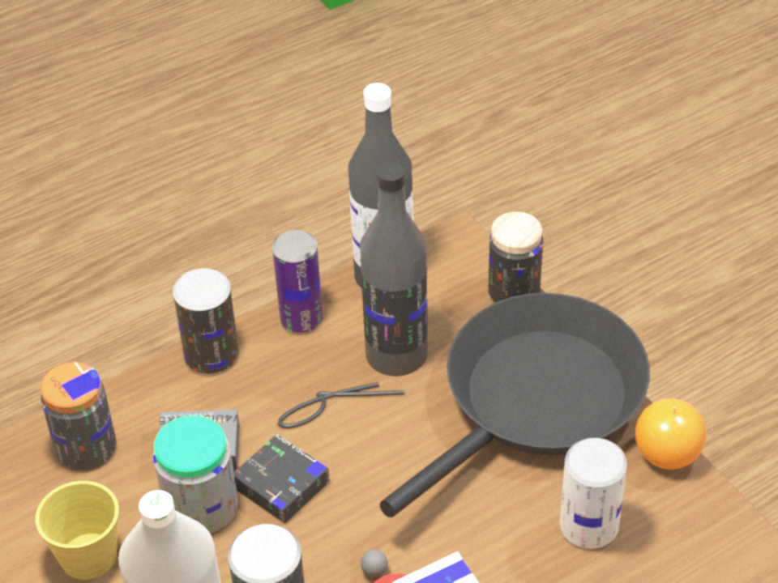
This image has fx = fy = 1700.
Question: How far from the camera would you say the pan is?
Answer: It's about 204 cm away.

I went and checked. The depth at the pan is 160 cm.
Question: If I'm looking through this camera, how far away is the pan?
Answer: The answer is 160 cm.

